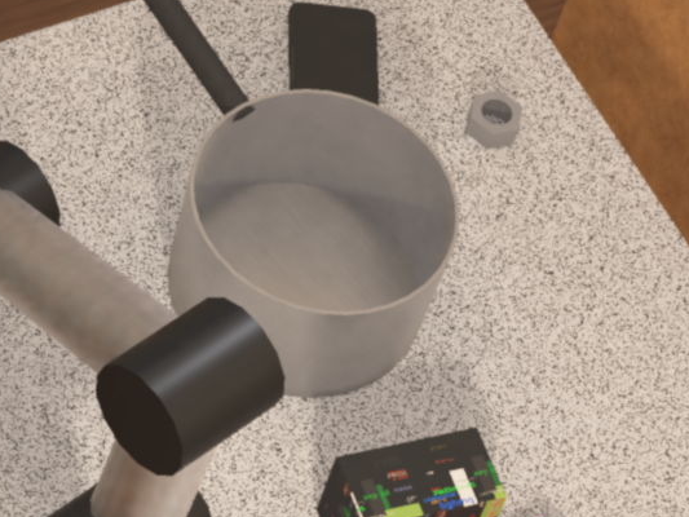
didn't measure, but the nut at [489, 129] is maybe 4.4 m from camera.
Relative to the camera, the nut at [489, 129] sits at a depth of 3.3 m.
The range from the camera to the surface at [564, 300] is 3.3 m.
